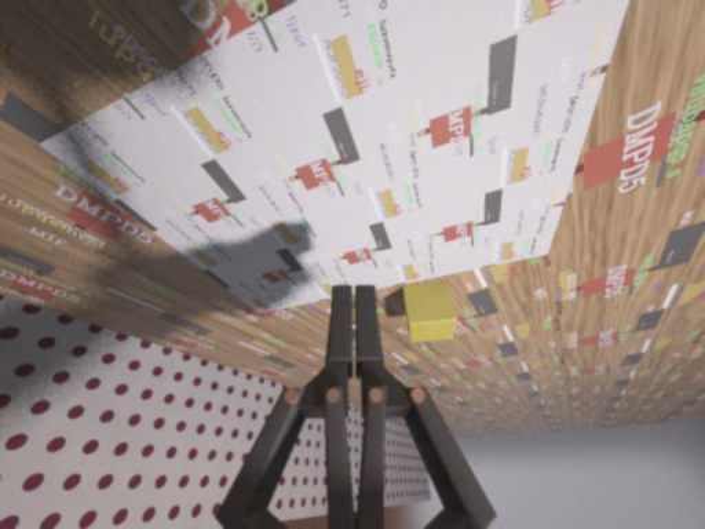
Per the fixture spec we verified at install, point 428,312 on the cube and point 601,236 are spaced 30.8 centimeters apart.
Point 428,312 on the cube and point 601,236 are 30.8 centimeters apart.
